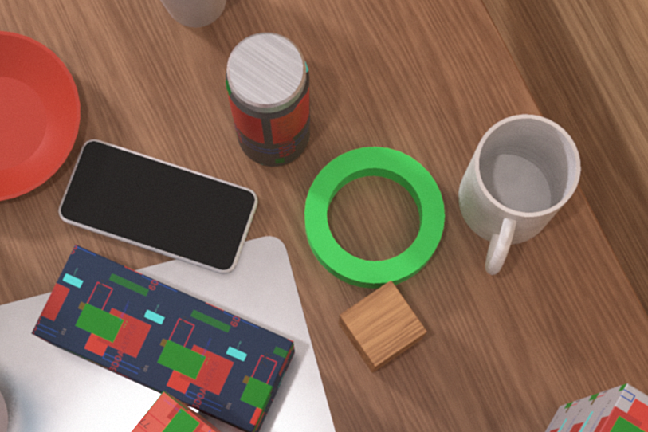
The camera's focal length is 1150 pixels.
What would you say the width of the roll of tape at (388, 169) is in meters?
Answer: Close to 0.11 meters.
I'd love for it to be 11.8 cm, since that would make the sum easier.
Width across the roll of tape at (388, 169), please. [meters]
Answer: roughly 0.11 meters
